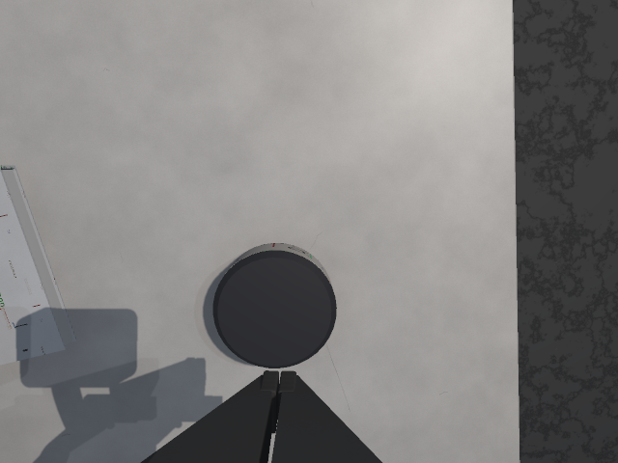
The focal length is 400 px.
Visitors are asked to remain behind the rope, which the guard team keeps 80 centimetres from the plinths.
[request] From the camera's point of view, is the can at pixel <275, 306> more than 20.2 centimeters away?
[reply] yes
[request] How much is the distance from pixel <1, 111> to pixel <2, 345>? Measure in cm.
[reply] The straight-line distance between pixel <1, 111> and pixel <2, 345> is 16.6 centimeters.
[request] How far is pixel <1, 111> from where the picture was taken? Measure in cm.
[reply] The range from the camera to pixel <1, 111> is 27.4 centimeters.
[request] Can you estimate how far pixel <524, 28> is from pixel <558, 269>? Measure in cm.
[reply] From pixel <558, 269> to pixel <524, 28> it is 71 centimeters.
